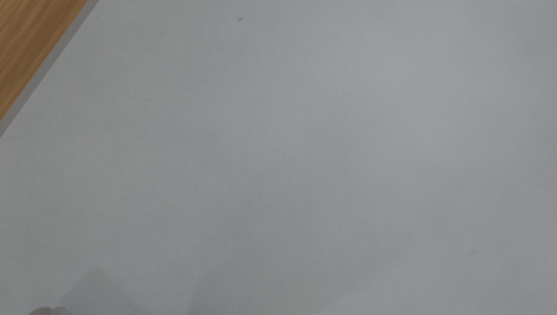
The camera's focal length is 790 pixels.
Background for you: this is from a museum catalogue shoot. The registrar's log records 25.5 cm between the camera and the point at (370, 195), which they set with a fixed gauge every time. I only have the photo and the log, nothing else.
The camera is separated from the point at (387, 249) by 25.7 cm.
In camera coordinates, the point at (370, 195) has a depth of 25.5 cm.
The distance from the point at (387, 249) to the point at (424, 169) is 2.9 cm.
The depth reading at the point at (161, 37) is 23.3 cm.
